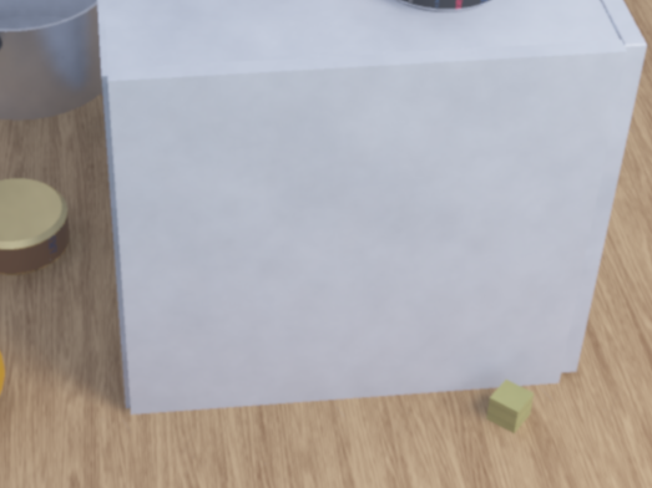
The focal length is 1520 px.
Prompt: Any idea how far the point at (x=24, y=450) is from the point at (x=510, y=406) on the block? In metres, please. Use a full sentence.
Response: A straight line from the point at (x=510, y=406) on the block to the point at (x=24, y=450) would be 0.34 m long.

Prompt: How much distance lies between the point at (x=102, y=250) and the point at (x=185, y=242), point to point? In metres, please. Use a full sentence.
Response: In the real scene, the point at (x=102, y=250) and the point at (x=185, y=242) are separated by 0.246 m, point to point.

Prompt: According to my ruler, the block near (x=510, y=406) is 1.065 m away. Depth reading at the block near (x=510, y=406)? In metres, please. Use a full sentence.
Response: Seen from the camera, the block near (x=510, y=406) lies at a depth of 1.065 m.

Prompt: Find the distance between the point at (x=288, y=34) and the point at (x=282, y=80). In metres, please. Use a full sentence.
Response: The distance from the point at (x=288, y=34) to the point at (x=282, y=80) is 0.04 m.

